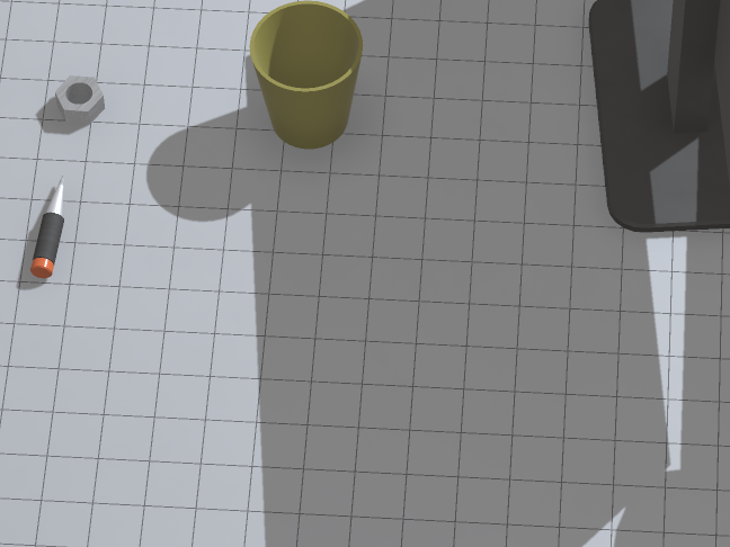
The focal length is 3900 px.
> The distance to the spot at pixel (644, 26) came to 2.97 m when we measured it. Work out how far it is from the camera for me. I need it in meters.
2.97 m
